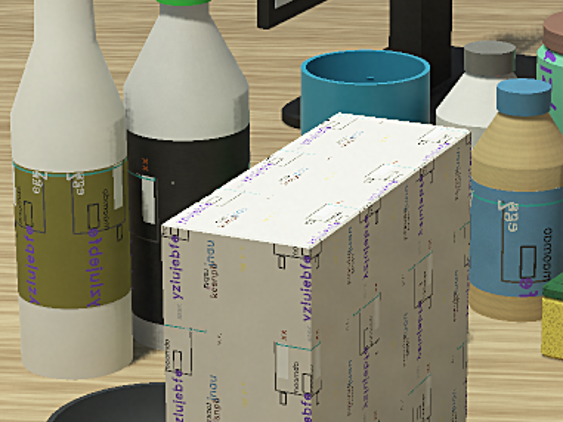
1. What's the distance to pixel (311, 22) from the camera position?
Approximately 200.1 centimetres.
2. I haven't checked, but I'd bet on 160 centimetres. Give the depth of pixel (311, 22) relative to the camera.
About 200.1 centimetres from the camera.
